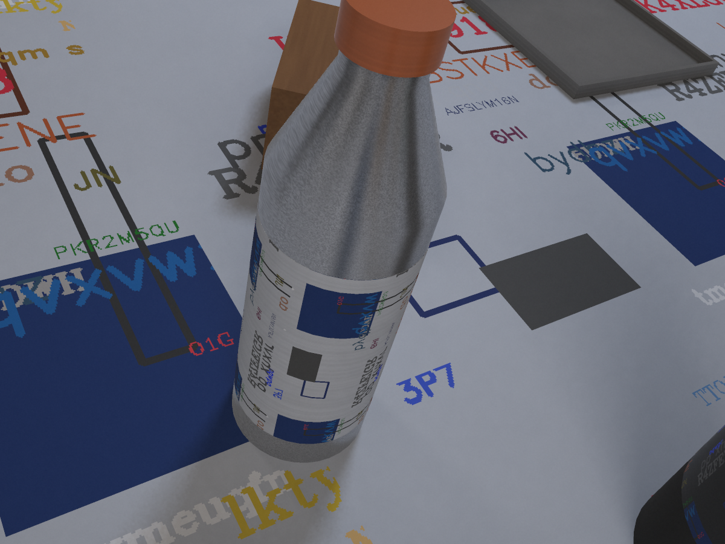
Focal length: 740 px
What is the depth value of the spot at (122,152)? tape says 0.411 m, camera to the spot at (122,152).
0.411 m
